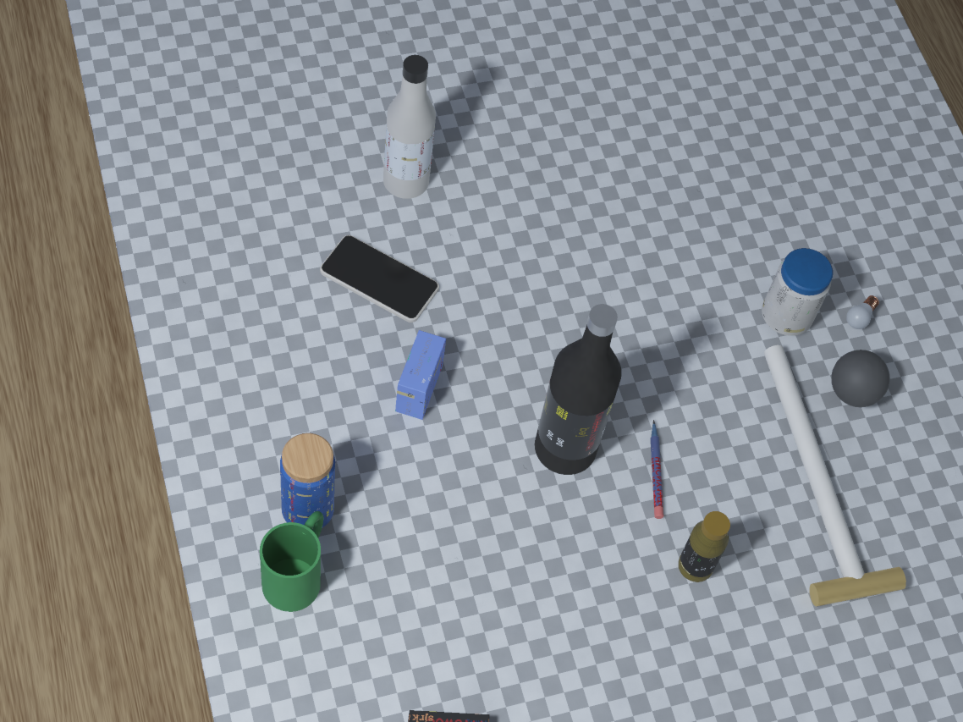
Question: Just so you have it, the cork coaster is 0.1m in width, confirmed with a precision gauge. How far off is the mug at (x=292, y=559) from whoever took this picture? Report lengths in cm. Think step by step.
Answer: Actual size ≈ 6.7 cm
Edge pixels: (260, 559), (320, 562)
Apparent size = √((320 − 260)² + (562 − 559)²) = 60 px
Focal length ≈ 1670 px
Depth = focal length × actual size ÷ apparent size = 1670 × 6.7 ÷ 60 = 186.5 cm
